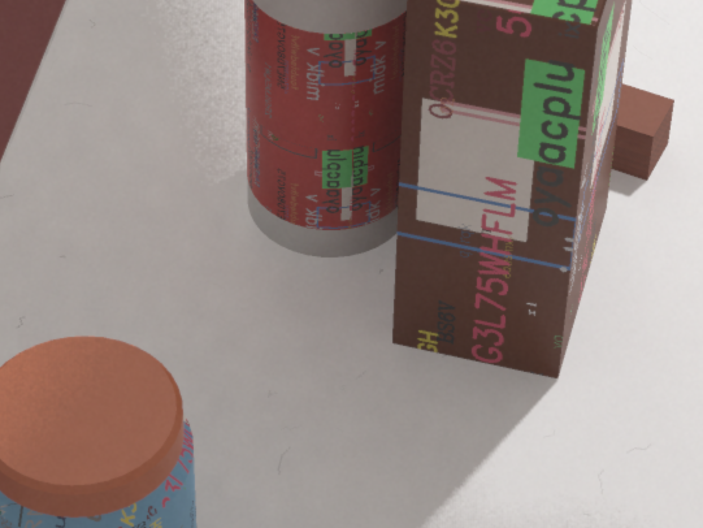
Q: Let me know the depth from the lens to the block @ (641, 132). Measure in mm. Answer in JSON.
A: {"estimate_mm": 990}
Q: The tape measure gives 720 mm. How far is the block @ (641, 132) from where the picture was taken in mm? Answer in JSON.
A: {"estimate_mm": 720}
